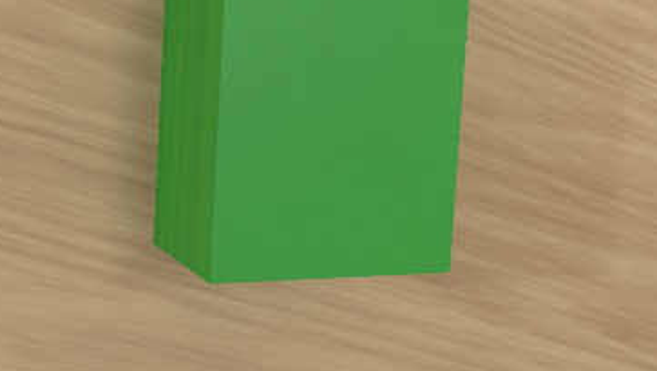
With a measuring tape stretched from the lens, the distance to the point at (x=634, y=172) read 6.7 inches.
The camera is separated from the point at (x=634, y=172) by 6.7 inches.
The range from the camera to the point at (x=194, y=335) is 5.5 inches.
